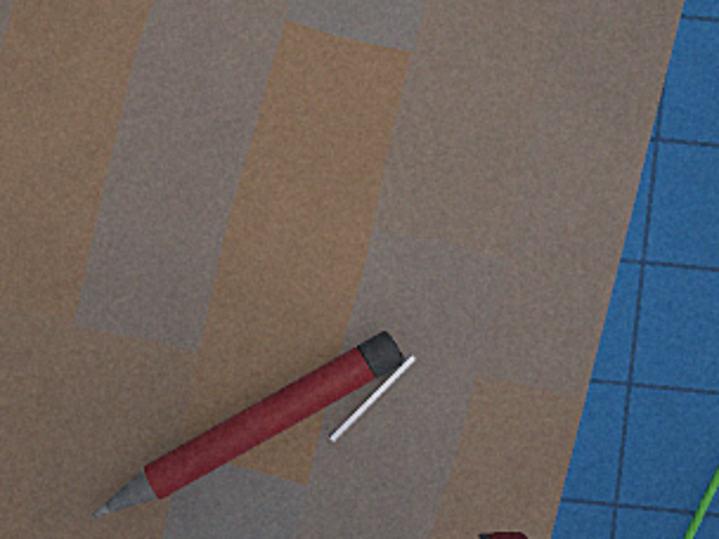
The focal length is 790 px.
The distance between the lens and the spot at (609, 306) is 0.336 m.
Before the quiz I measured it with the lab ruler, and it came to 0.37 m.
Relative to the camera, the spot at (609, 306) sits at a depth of 0.37 m.
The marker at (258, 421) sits 0.331 m from the camera.
